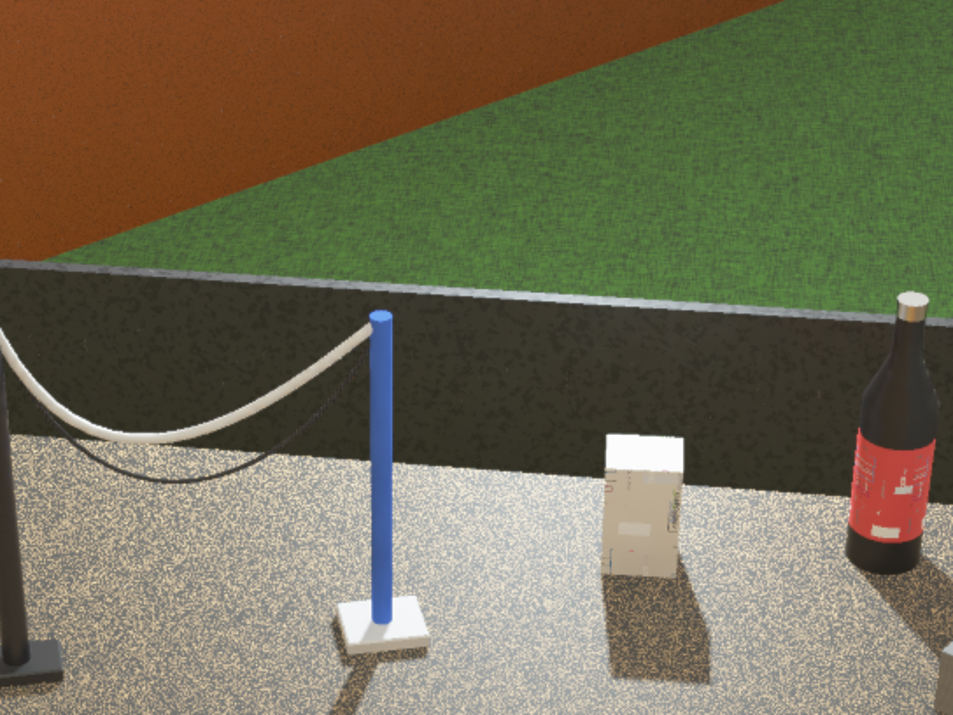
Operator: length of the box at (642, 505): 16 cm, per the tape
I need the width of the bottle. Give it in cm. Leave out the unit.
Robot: 8
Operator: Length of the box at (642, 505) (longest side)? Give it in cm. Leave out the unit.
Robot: 16
